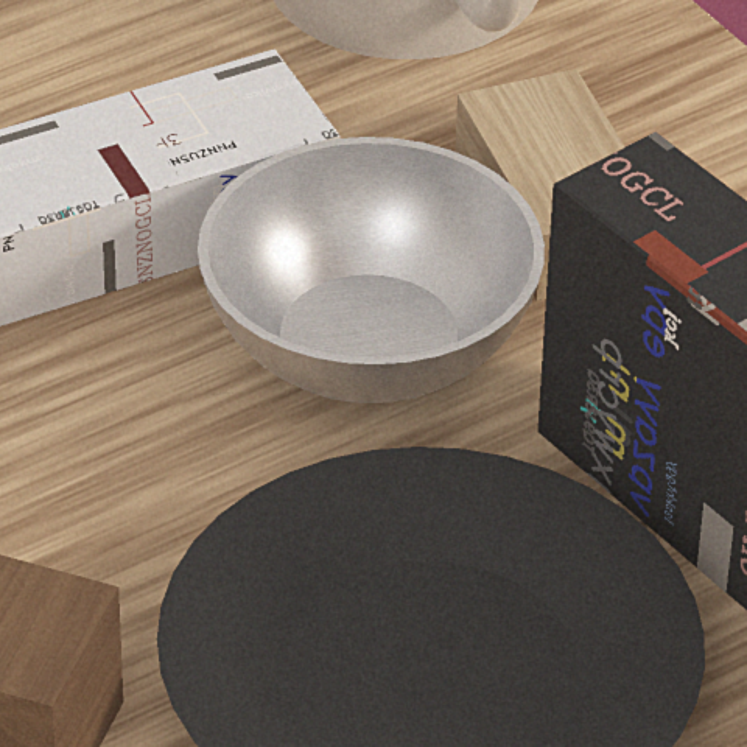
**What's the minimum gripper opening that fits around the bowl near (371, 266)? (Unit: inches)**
Roughly 3.8in.

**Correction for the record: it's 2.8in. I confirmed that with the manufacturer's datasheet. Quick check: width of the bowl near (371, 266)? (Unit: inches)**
2.8in.

